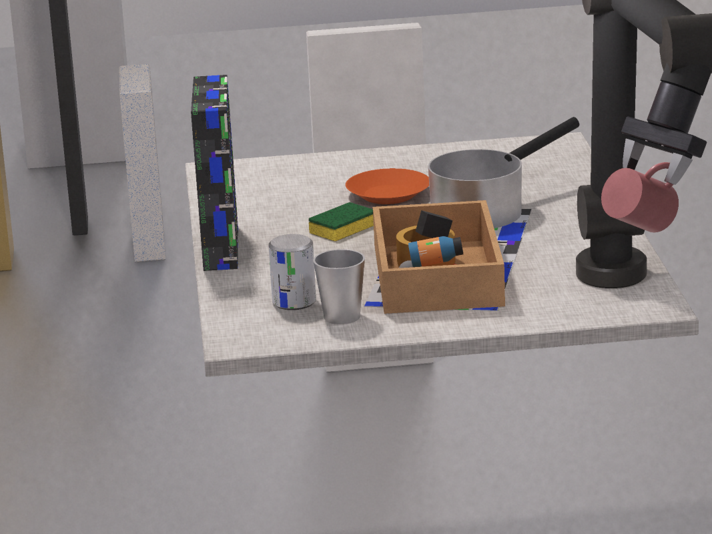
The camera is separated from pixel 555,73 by 7.54 meters.
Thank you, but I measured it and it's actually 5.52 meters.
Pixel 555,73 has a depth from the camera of 5.52 meters.
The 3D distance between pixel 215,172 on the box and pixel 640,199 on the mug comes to 0.6 meters.
